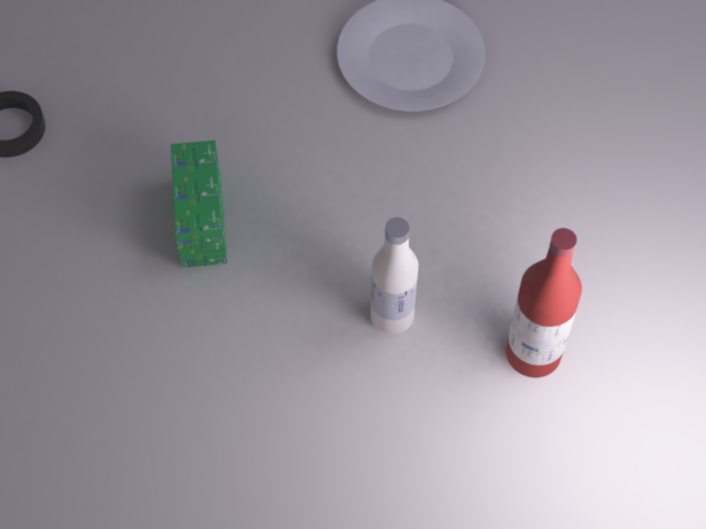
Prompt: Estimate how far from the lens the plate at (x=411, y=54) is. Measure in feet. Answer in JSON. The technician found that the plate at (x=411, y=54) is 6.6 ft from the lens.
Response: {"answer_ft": 6.6}

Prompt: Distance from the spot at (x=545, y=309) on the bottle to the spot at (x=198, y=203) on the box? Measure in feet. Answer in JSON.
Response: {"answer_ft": 1.6}

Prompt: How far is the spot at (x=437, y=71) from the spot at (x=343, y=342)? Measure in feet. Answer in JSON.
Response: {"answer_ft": 1.5}

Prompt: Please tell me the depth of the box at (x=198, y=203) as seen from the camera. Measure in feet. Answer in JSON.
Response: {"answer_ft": 5.8}

